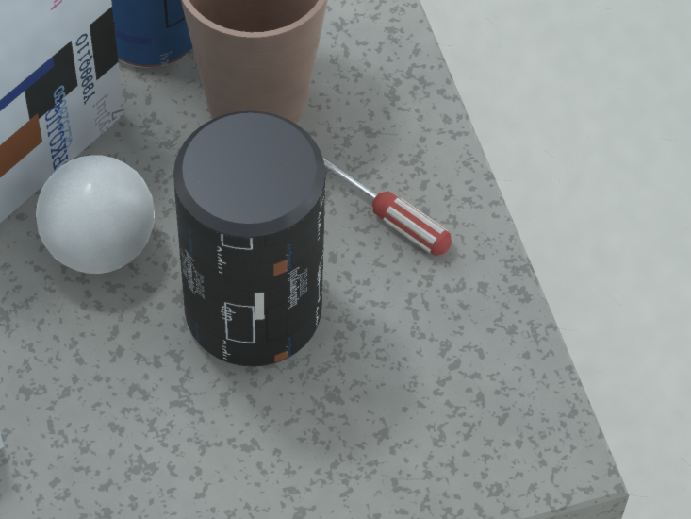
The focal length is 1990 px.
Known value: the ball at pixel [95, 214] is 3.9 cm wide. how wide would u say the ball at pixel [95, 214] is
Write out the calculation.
Real span = 3.9 cm (from the question)
Answer: 3.9 cm
